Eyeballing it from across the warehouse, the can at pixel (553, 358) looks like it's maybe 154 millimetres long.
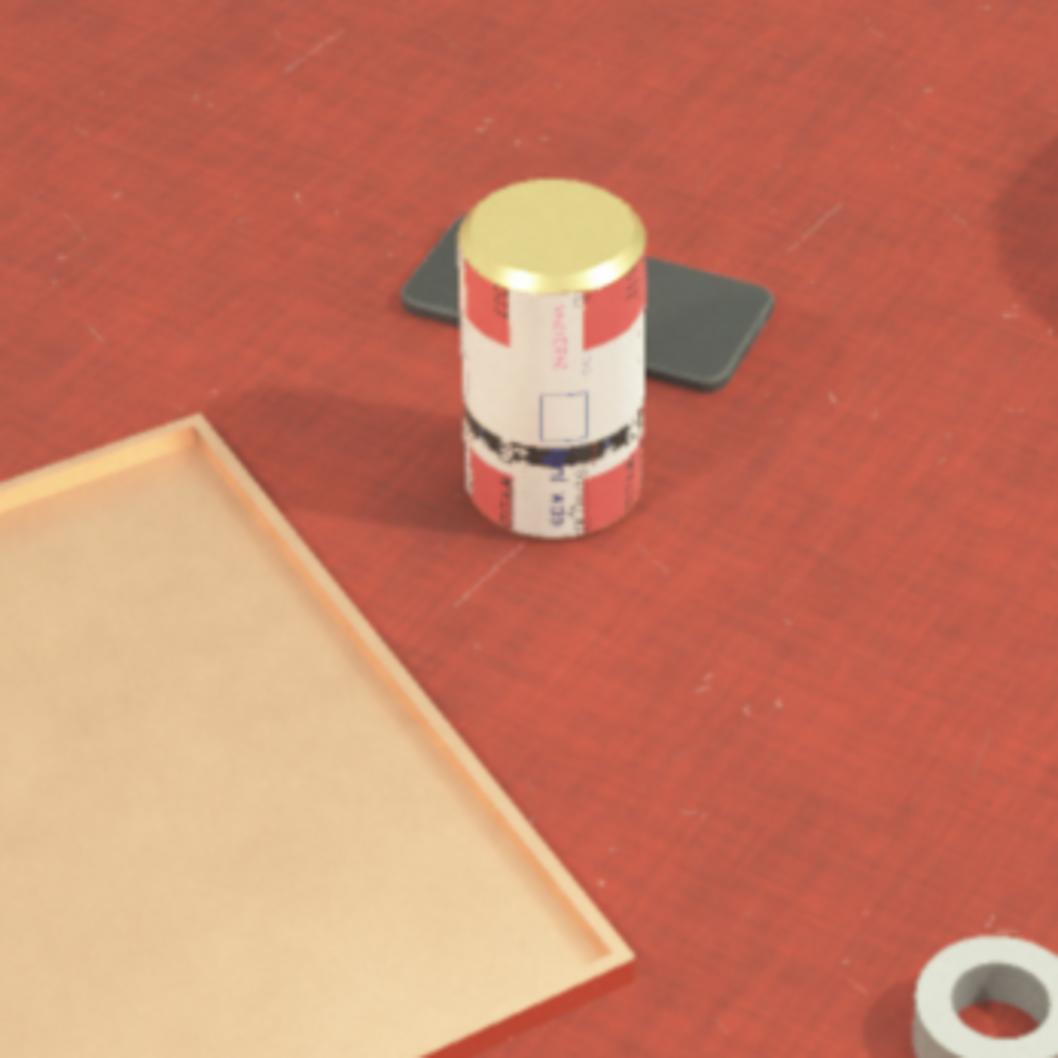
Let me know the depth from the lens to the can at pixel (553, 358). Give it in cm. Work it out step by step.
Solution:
Actual size ≈ 13.3 cm
Edges: (551, 181), (551, 538)
Size in pixels = 538 - 181 = 357 px
Focal length ≈ 3100 px
Depth = focal length · actual size / size in pixels = 3100 · 13.3 / 357 = 115.5 cm
